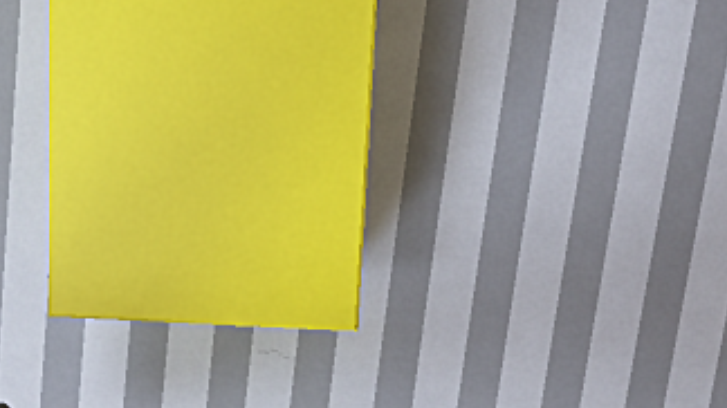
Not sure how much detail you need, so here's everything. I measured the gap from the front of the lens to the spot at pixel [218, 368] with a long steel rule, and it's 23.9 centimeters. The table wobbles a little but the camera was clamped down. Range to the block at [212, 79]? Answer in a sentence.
The depth is 17.9 centimeters.
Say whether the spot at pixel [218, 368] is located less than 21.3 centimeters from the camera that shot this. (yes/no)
No
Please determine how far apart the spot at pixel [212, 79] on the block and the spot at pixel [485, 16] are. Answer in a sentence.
I get 7.3 centimeters.
